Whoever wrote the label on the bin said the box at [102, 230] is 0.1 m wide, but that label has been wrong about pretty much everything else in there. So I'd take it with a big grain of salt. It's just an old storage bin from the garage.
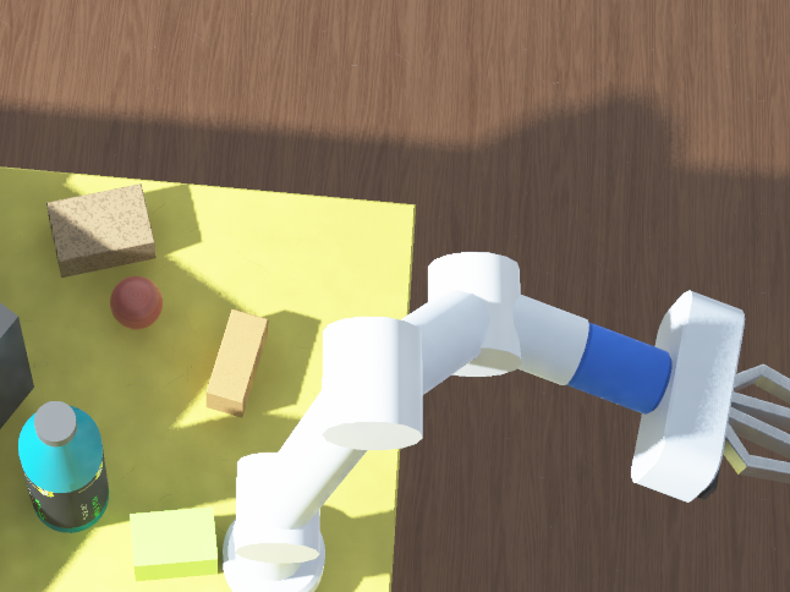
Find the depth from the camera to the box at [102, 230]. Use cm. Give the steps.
True span ≈ 7.8 cm
Opposite edges: (54, 240), (149, 220)
Span in the image = √((149 − 54)² + (240 − 220)²) = 97 px
Focal length ≈ 2350 px
Depth = focal length × true span / span in the image = 2350 × 7.8 / 97 = 189.0 cm
